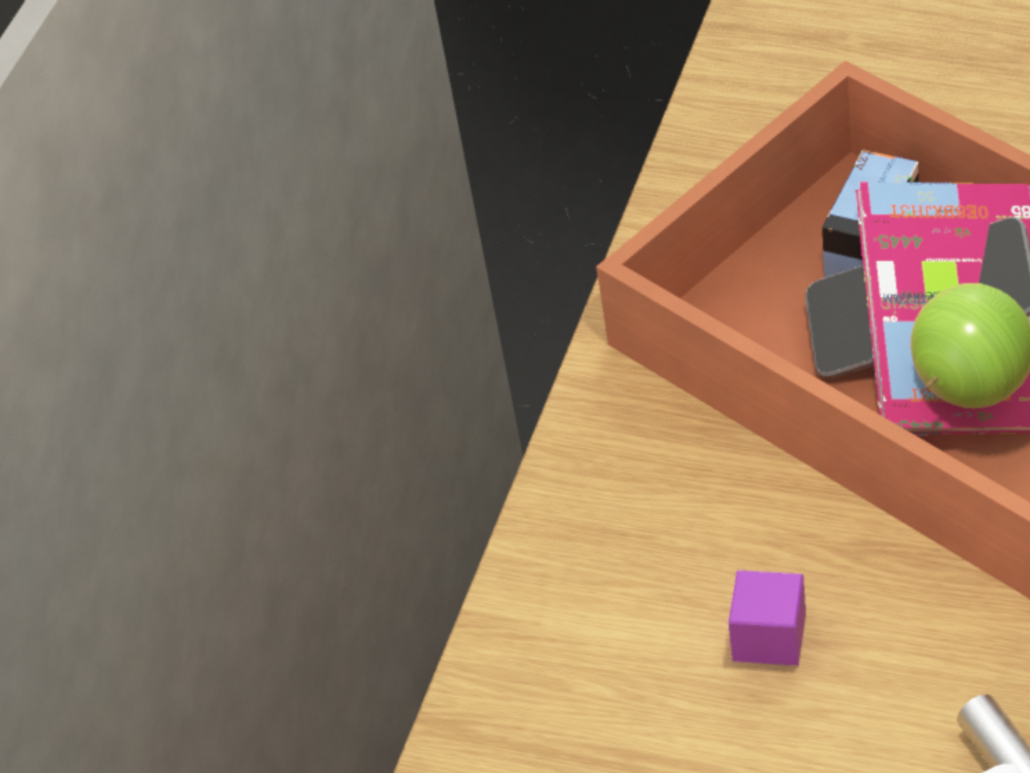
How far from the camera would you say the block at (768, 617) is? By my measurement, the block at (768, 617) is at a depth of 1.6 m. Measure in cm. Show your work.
Depth ≈ 160.0 cm (given)
No estimate is needed, so the answer is 160.0 cm.
